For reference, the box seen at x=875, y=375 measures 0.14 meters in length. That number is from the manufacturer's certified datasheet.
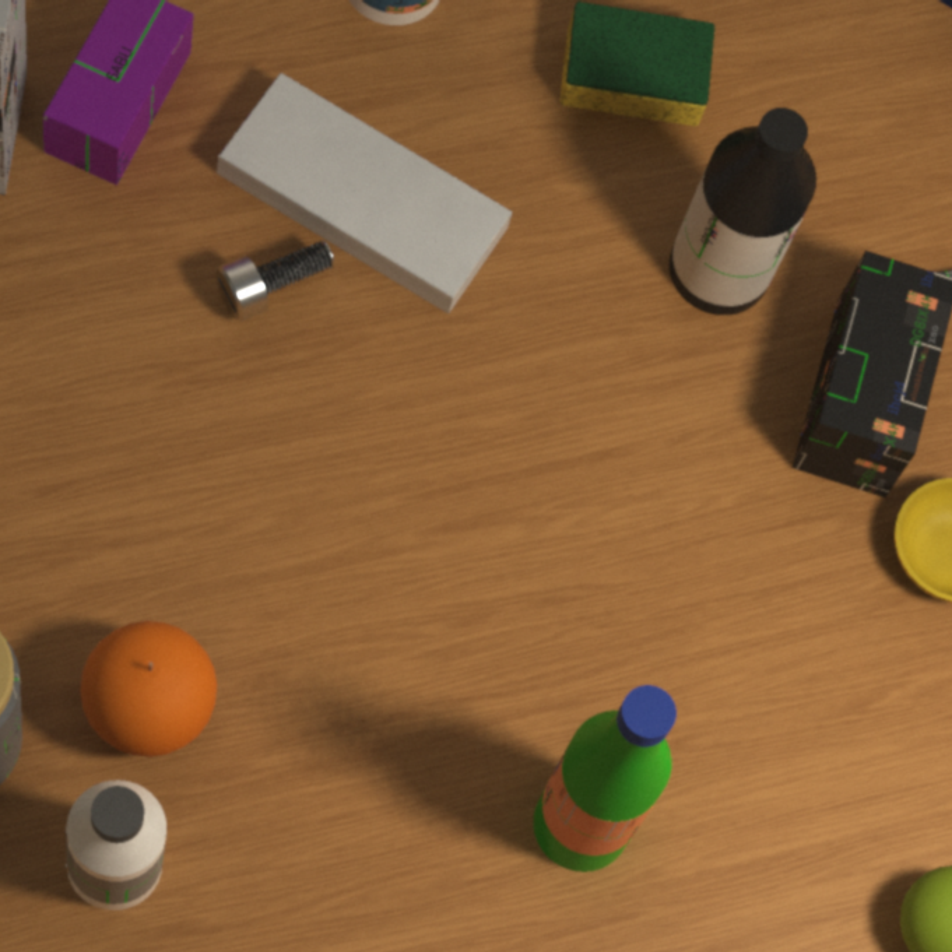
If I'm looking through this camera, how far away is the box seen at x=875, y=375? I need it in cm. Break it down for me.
Real size ~ 14.0 cm, as given
Endpoints: (847, 484), (907, 264)
Size in the image = sqrt((907 - 847)**2 + (484 - 264)**2) = 228 px
Focal length ~ 3030 px
Depth = focal length * real size / size in the image = 3030 * 14.0 / 228 = 186.1 cm
